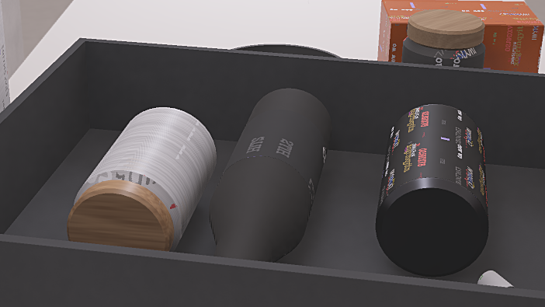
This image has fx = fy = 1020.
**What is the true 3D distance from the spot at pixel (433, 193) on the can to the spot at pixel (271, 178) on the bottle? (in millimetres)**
95 millimeters

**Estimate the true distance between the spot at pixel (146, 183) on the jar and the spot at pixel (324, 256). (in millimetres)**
124 millimeters

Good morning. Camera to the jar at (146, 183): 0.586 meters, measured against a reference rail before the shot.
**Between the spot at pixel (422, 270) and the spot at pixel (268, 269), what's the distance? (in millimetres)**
157 millimeters

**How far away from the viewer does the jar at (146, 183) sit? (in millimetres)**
586 millimeters

